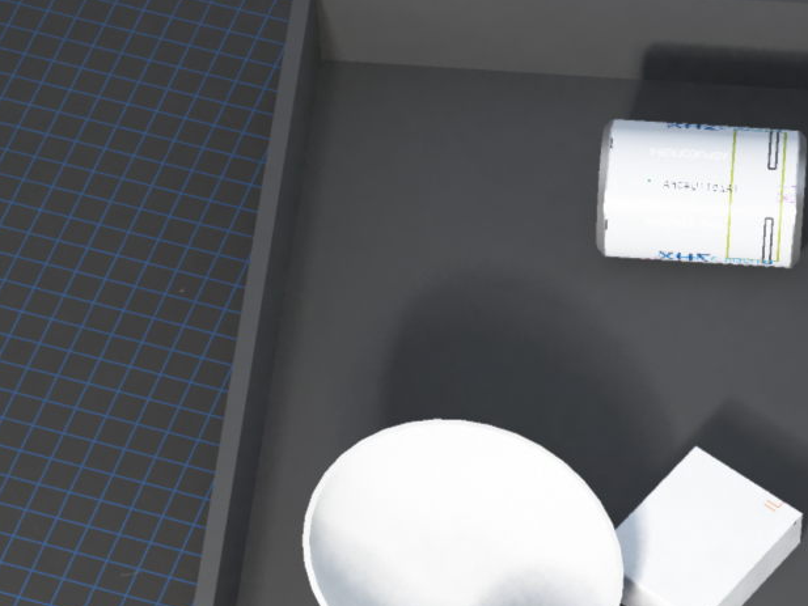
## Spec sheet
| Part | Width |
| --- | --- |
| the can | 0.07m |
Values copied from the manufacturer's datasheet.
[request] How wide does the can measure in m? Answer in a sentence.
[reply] The true width of the can is 0.07m.
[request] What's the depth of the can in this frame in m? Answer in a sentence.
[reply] The camera is separated from the can by 1.96m.
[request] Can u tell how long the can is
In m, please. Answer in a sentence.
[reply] The overall length of the can works out to 0.11m.
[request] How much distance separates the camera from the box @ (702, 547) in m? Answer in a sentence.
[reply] Relative to the camera, the box @ (702, 547) sits at a depth of 1.88m.
